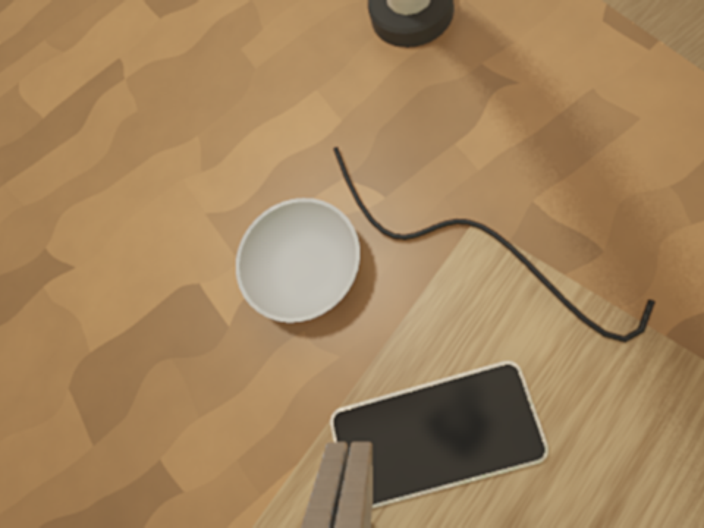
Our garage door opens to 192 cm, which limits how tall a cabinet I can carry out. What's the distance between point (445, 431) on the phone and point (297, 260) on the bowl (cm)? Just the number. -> 19.7
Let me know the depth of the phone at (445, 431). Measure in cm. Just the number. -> 33.4
